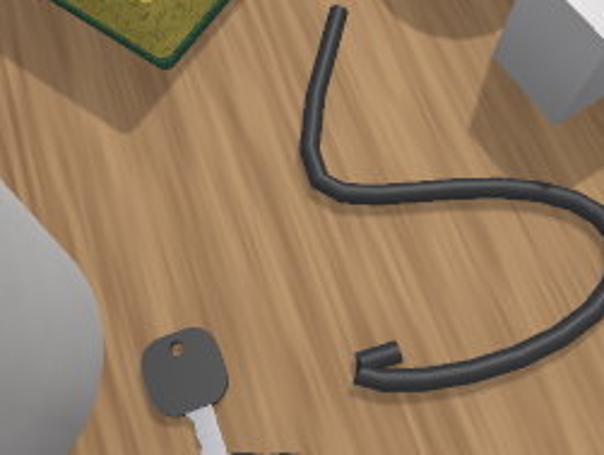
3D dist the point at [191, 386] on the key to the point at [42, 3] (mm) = 137
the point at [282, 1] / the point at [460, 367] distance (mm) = 128
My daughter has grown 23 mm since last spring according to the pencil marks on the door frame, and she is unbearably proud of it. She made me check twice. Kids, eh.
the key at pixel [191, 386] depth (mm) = 204
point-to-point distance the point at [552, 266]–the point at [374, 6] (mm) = 99
